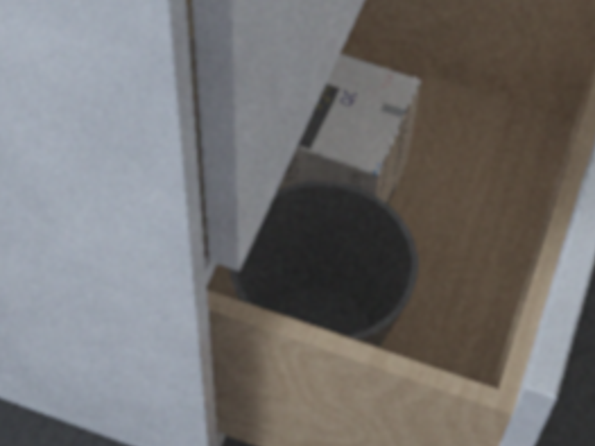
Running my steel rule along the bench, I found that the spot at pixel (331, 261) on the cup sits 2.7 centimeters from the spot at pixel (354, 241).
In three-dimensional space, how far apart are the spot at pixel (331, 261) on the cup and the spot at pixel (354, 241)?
2.7 centimeters
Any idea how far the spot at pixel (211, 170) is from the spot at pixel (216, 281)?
29 centimeters
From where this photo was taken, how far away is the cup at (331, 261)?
75.9 centimeters
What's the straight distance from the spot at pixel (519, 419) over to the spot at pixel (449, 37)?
33.3 centimeters
